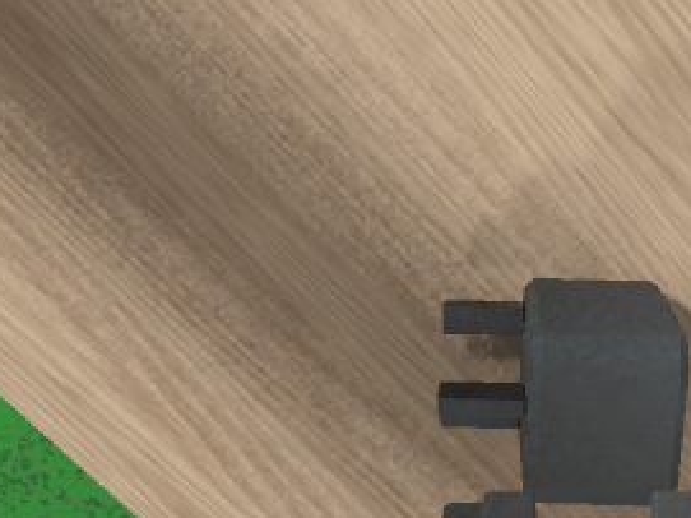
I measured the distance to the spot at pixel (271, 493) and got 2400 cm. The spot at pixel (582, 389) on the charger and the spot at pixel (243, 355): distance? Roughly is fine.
About 8 cm
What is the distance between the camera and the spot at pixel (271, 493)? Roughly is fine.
About 23 cm, going by the photo. Is 2400 cm a typo?
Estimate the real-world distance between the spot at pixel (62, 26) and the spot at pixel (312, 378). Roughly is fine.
About 9 cm
